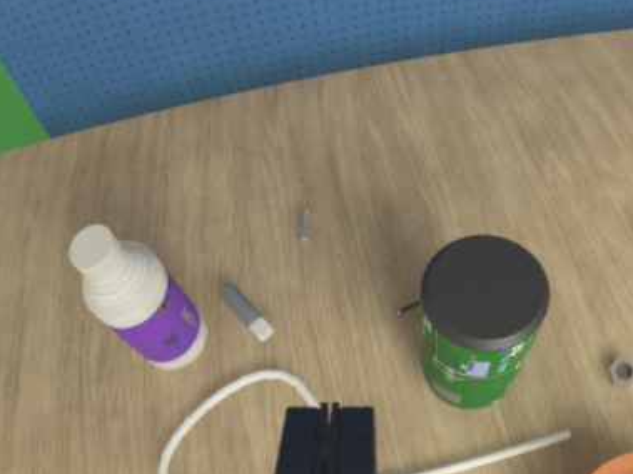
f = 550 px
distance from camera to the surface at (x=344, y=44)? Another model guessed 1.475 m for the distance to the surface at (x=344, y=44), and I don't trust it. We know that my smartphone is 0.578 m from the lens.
I'd estimate 0.658 m.
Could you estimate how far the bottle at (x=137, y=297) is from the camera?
Close to 0.325 m.
